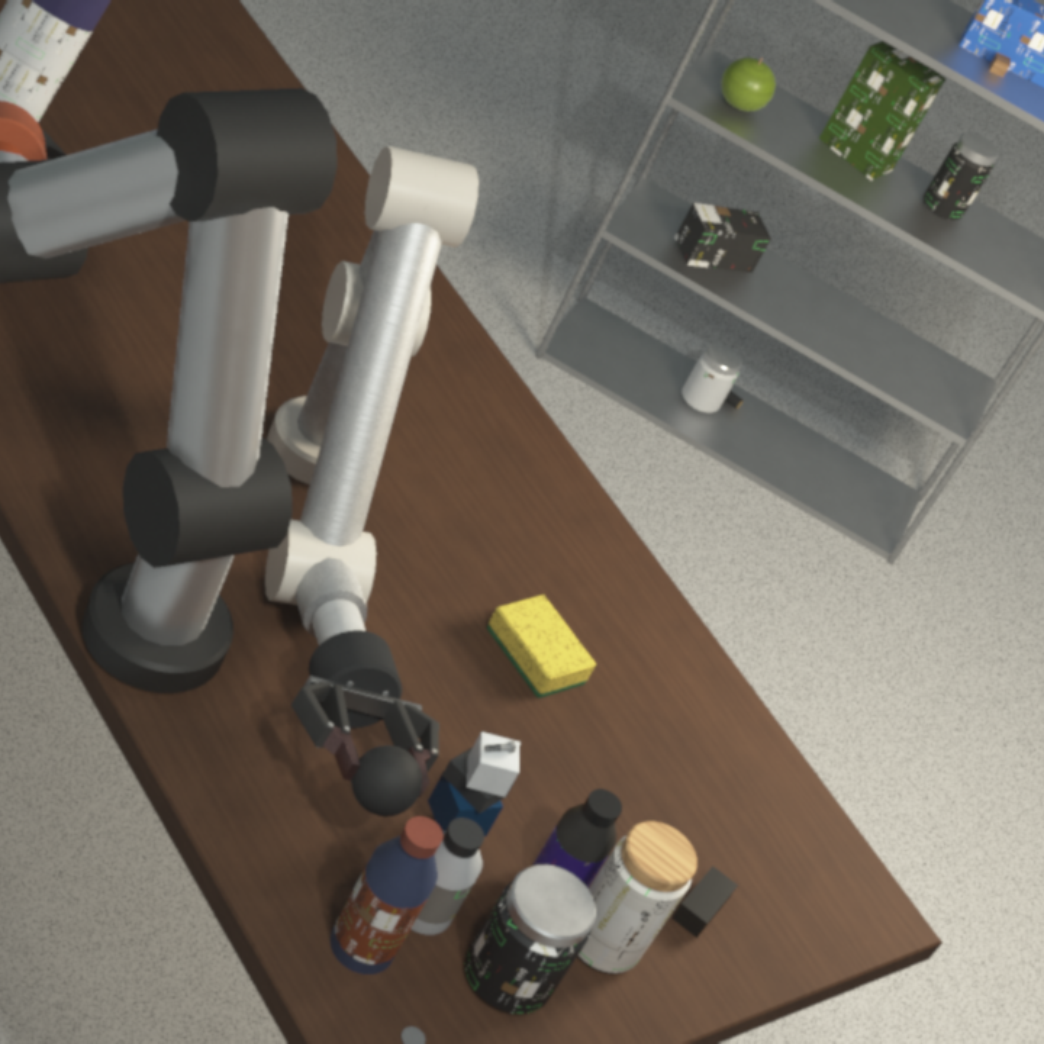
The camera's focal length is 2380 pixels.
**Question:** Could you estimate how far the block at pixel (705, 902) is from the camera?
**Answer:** Close to 2.04 m.

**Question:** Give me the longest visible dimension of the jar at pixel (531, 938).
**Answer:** It's about 0.12 m long.

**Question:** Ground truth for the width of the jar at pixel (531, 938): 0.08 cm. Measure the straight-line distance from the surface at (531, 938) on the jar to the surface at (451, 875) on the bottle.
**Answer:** About 0.09 m.

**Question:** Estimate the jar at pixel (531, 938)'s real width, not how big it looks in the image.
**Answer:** I think there's been a mix-up: it looks like 0.08 m, not 0.08 cm.

